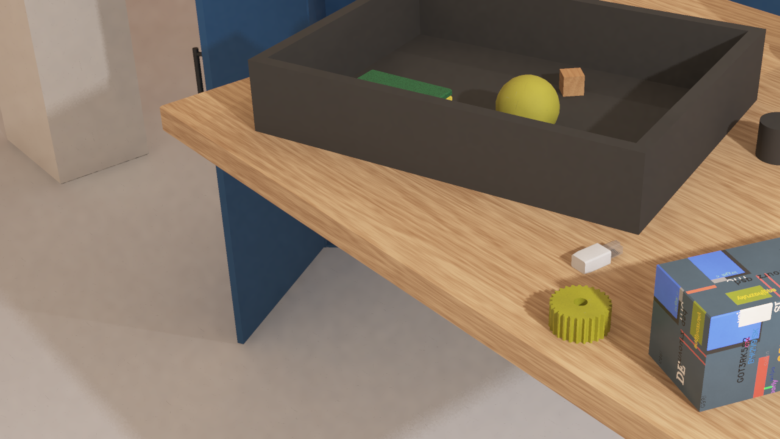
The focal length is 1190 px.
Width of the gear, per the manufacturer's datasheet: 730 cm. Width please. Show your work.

730 cm can't be right, so I'll go by the picture.
Depth: about 84.5 cm
Edge pixels: (549, 312), (610, 316)
Size in the image = sqrt((610 - 549)^2 + (316 - 312)^2) = 61 px
True size = depth * size in the image / focal length = 84.5 * 61 / 1190 = 4.3 cm
